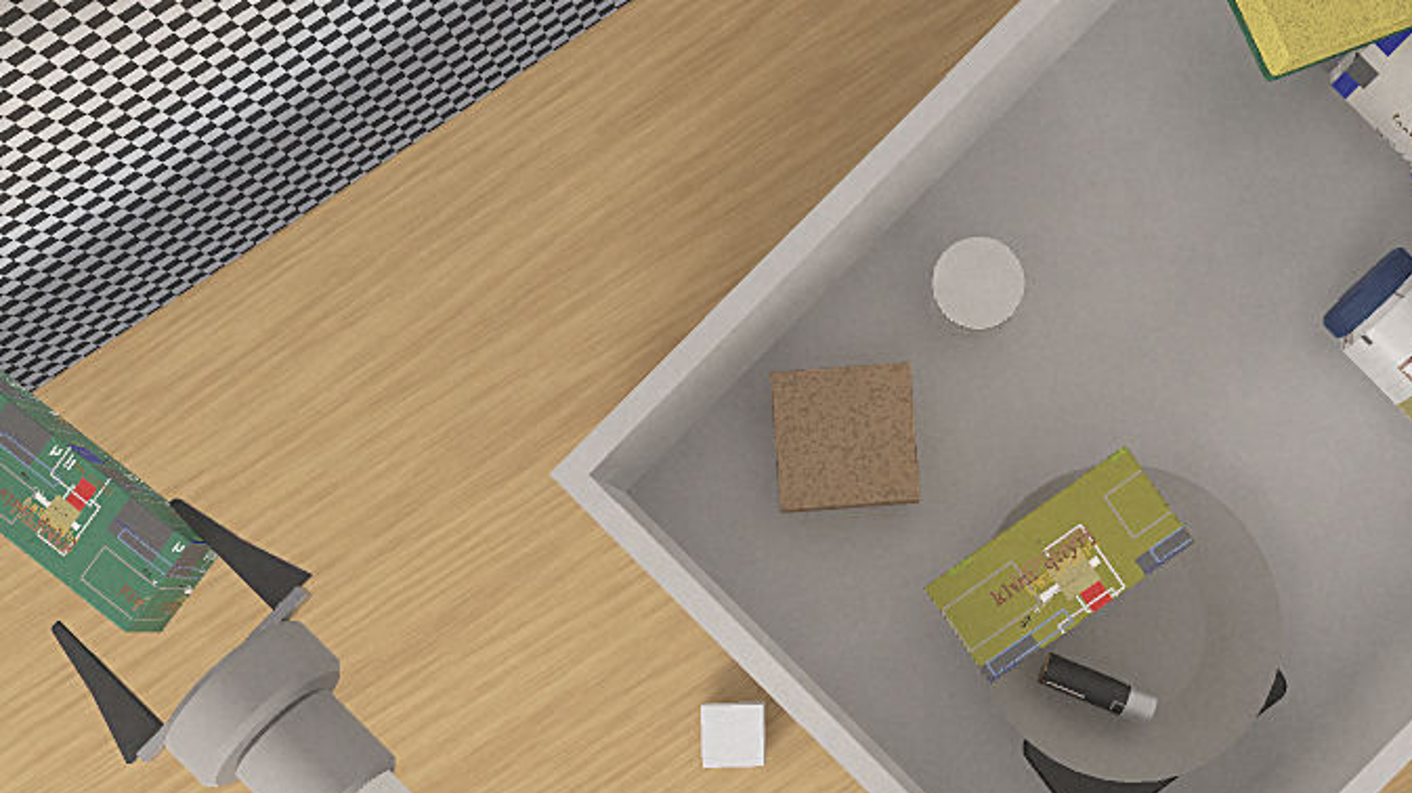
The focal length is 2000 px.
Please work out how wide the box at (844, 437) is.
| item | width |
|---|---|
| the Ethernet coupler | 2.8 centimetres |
7.7 centimetres

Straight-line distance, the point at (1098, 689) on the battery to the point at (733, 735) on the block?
20.5 centimetres

